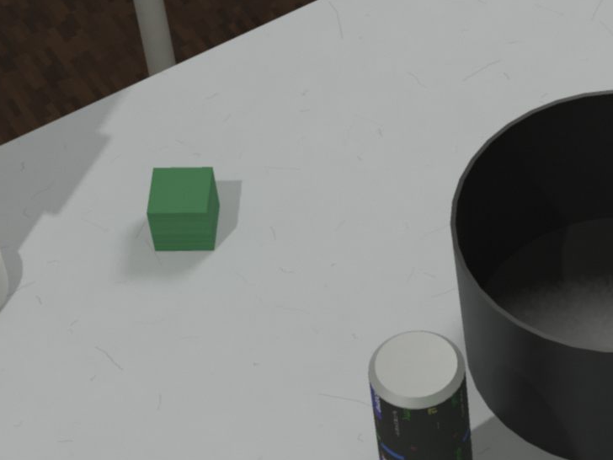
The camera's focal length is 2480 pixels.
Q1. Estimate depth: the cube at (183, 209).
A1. ~5.2 ft

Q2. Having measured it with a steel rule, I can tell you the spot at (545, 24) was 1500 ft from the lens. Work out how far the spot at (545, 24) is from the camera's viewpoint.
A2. It looks closer to 5.6 ft, so I'd double-check that 1500 ft.

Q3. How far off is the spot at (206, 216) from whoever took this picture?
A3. ~5.2 ft

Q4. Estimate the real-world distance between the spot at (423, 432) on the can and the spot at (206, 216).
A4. ~0.9 ft

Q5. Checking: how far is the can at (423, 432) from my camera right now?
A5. ~4.4 ft

